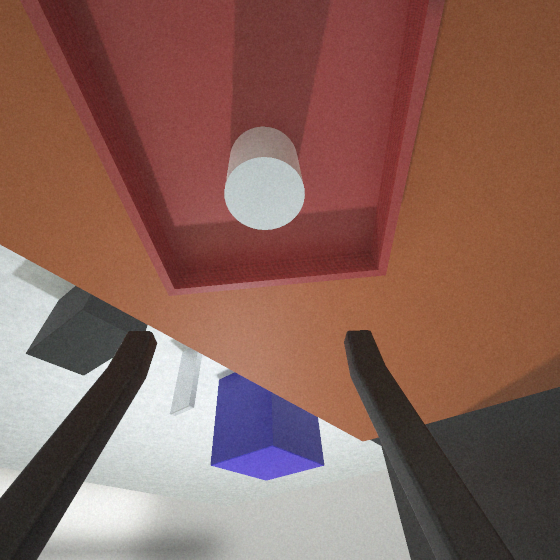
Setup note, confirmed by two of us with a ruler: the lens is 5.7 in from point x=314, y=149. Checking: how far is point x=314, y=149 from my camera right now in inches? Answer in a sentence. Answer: The camera is 5.7 in from point x=314, y=149.
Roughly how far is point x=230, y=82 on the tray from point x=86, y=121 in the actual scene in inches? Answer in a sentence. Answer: It comes to 2.2 in.
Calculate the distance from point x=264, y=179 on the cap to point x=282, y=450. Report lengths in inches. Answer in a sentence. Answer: I get 73.3 in.
